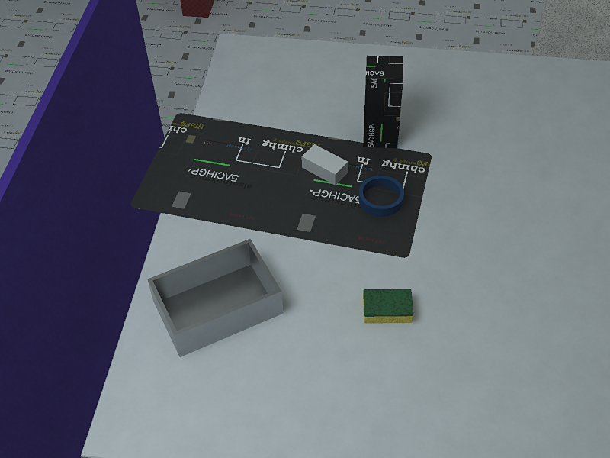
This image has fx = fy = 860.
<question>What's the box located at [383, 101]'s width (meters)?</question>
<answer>0.07</answer>
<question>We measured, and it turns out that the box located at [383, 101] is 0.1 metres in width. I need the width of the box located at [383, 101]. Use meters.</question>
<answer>0.1</answer>
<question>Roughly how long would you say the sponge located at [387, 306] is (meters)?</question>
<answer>0.12</answer>
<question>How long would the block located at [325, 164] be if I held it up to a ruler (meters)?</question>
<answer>0.13</answer>
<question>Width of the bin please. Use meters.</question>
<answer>0.29</answer>
